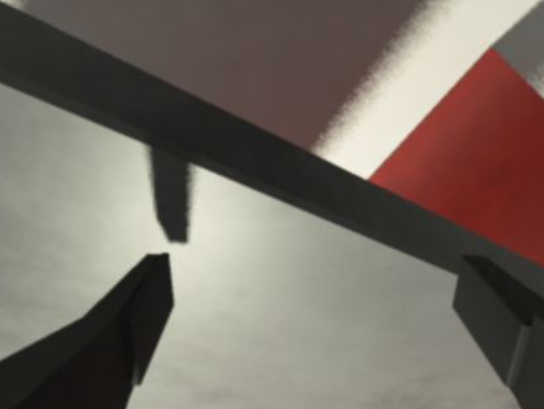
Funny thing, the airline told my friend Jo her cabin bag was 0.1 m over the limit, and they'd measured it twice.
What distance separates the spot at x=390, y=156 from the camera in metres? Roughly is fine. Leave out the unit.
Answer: 1.01
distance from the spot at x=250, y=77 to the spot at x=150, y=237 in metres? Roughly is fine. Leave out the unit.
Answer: 0.81
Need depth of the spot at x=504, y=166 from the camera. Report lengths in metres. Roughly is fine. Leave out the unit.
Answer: 0.68
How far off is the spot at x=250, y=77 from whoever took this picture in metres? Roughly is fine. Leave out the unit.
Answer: 0.87
